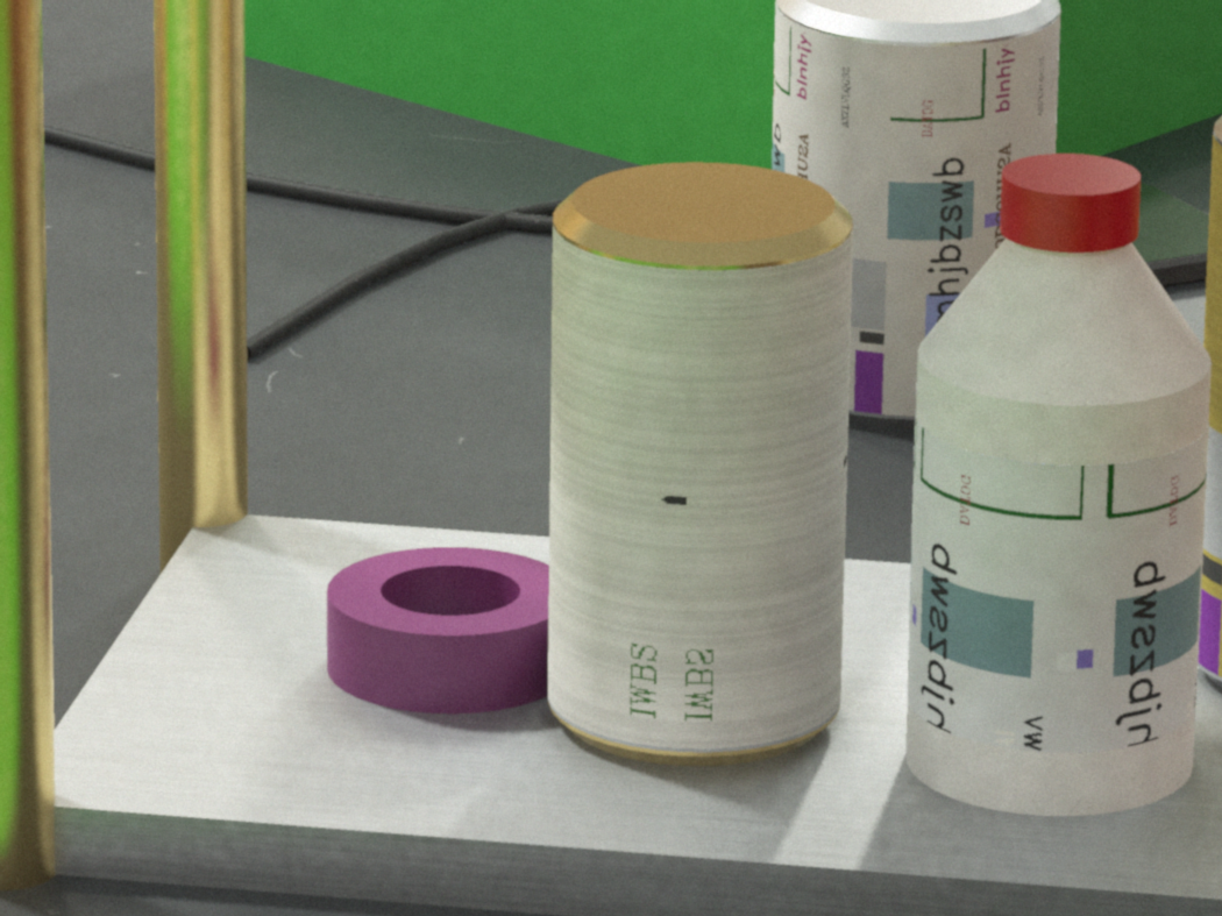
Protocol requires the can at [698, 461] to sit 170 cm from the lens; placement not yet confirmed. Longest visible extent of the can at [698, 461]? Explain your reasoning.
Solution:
Depth ≈ 147.7 cm
Edge pixels: (693, 765), (704, 163)
Size in the image = sqrt((704 - 693)^2 + (765 - 163)^2) = 602 px
Focal length ≈ 6660 px
Real size = depth * size in the image / focal length = 147.7 * 602 / 6660 = 13.4 cm
